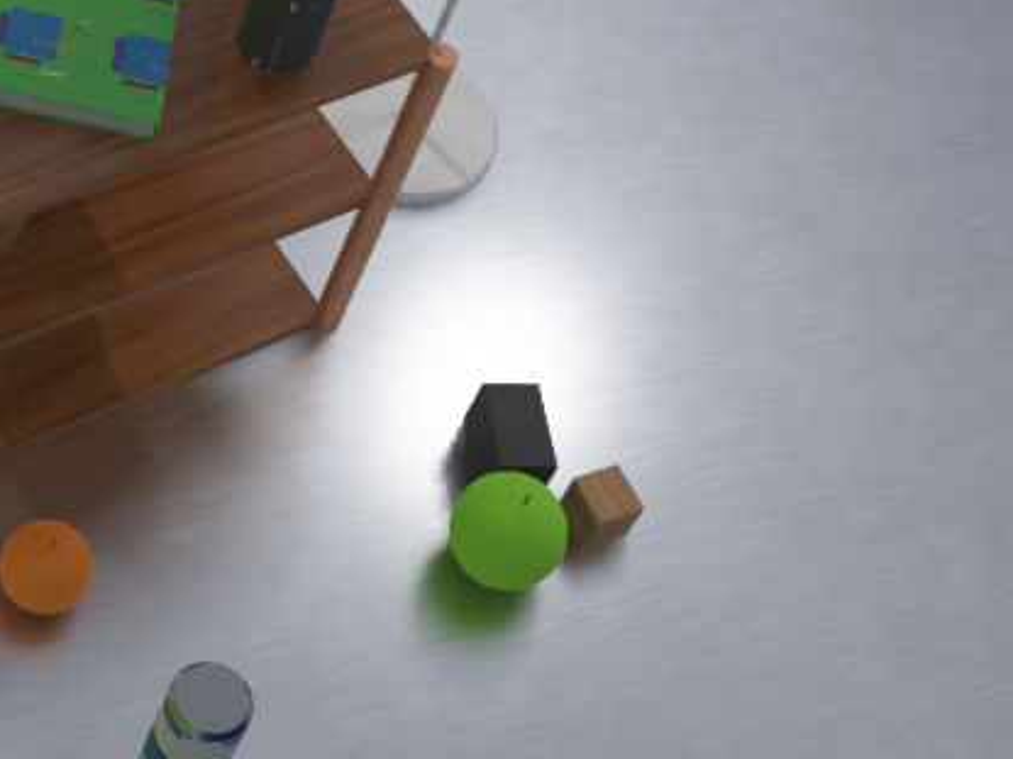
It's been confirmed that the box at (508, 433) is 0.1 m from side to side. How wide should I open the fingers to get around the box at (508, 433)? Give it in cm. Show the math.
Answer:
Physical size ≈ 10.0 cm (as stated)
So the width is 10.0 cm.
